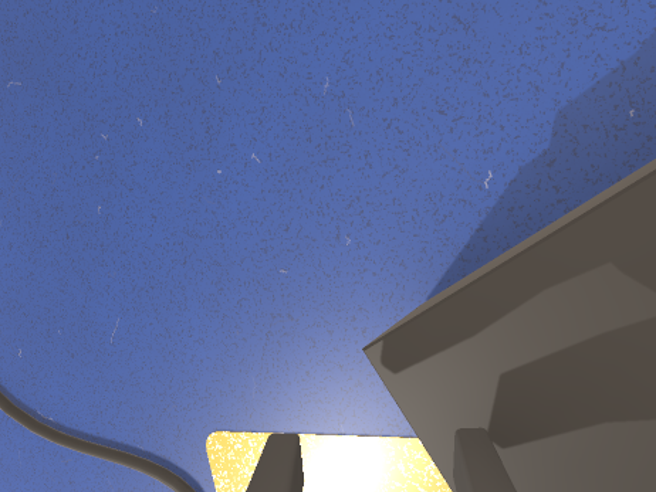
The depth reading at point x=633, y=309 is 94 mm.
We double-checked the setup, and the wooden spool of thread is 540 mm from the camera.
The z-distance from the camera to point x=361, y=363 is 189 mm.
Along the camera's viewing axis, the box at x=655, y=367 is 93 mm out.
